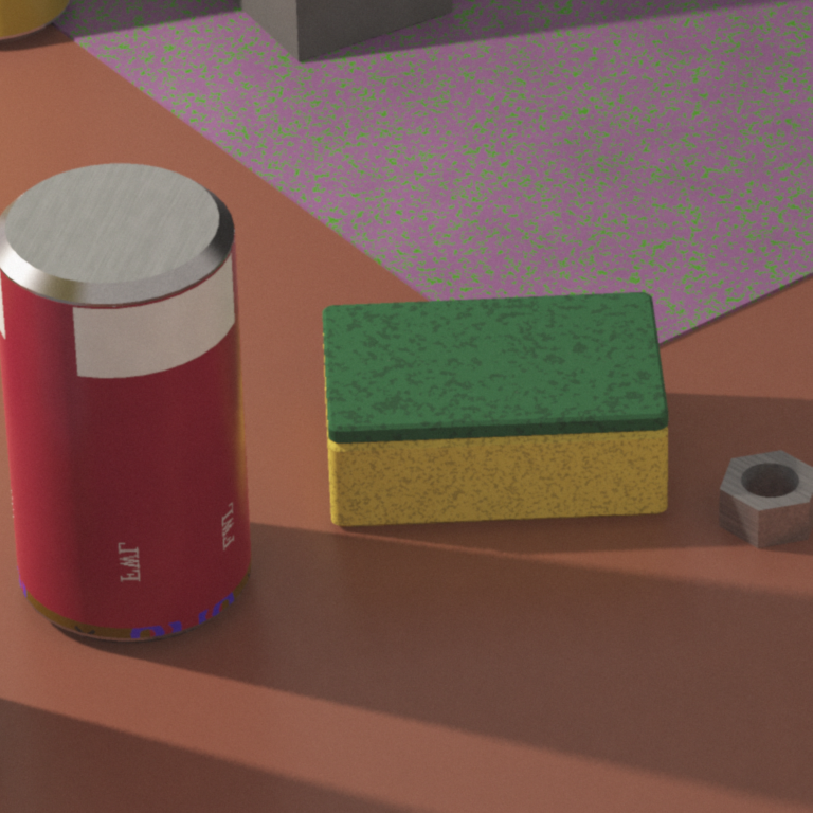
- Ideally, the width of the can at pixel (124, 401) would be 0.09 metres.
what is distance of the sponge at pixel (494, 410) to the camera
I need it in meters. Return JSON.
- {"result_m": 1.46}
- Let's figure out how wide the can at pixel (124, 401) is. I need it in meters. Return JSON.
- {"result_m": 0.07}
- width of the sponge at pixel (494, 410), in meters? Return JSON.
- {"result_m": 0.1}
